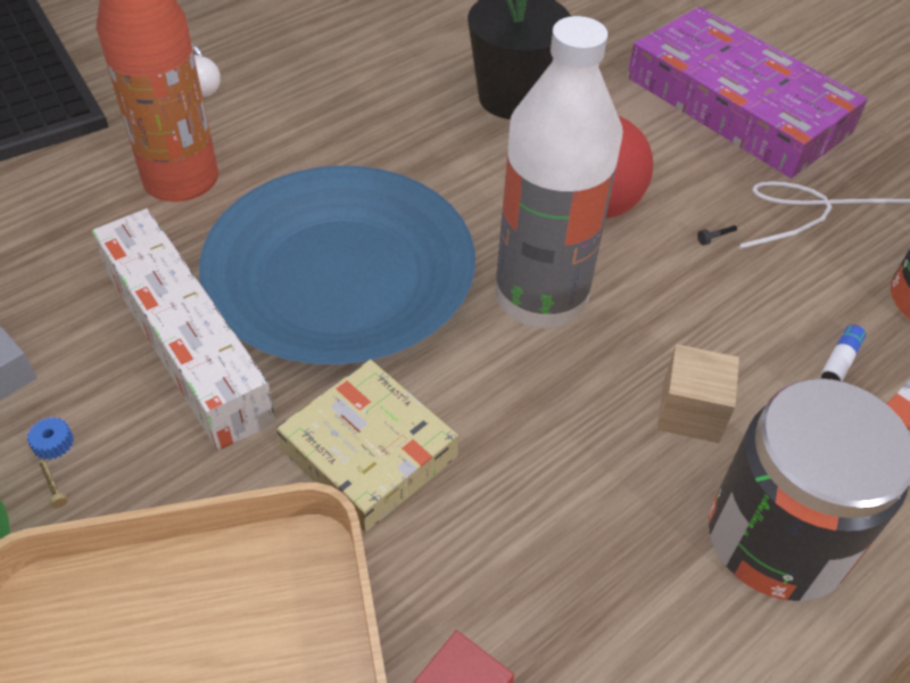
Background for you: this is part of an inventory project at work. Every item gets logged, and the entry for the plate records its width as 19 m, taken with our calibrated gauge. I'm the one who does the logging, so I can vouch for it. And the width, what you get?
19 m can't be right. It looks like about 19.4 centimetres.
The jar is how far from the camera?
about 47 centimetres
